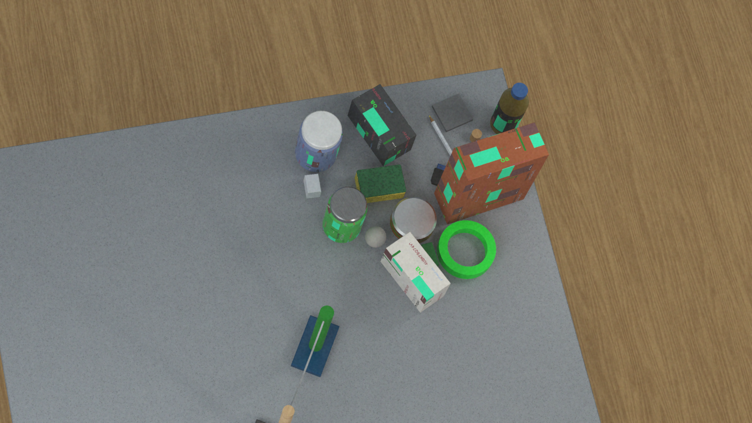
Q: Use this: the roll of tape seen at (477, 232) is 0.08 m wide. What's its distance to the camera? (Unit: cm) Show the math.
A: Actual size ≈ 8.0 cm (given)
Edge pixels: (440, 236), (492, 262)
Size in the image = √((492 - 440)² + (262 - 236)²) = 58 px
Focal length ≈ 1830 px
Distance = focal length · actual size / size in the image = 1830 · 8.0 / 58 = 252.4 cm
